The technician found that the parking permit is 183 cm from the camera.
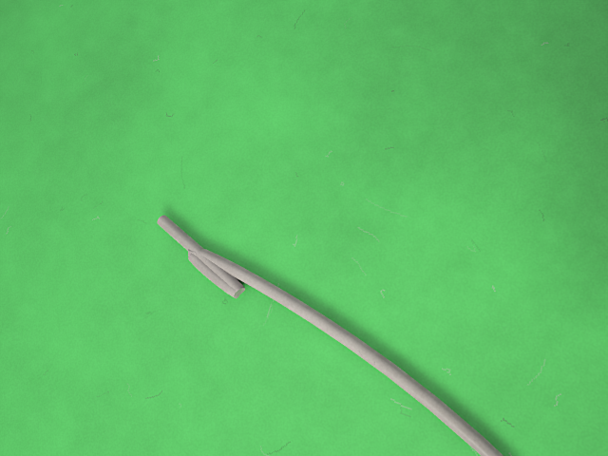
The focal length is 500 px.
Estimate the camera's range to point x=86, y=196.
I'd say 23 cm.
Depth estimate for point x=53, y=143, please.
The depth is 25 cm.
